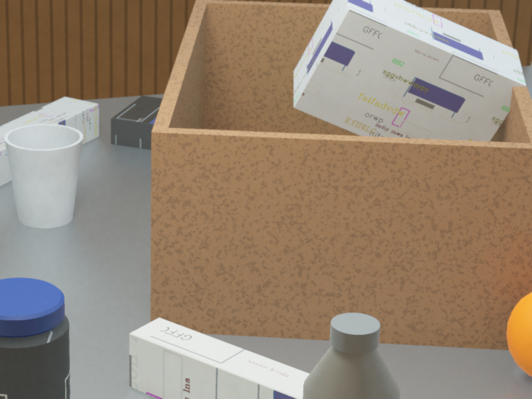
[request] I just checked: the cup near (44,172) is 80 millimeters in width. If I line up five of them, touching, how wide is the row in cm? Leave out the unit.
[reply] 40
